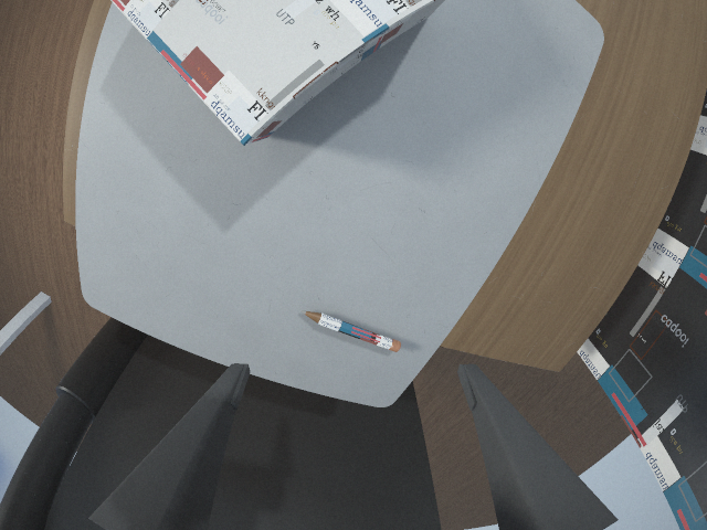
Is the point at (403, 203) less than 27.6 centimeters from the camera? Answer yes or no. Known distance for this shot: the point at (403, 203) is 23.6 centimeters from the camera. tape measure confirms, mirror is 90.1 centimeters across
yes

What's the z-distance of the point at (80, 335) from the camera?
It's 157 centimeters away.

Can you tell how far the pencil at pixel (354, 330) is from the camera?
It's 28.3 centimeters away.

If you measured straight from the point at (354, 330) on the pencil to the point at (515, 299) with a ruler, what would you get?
Straight line: 16.8 centimeters.

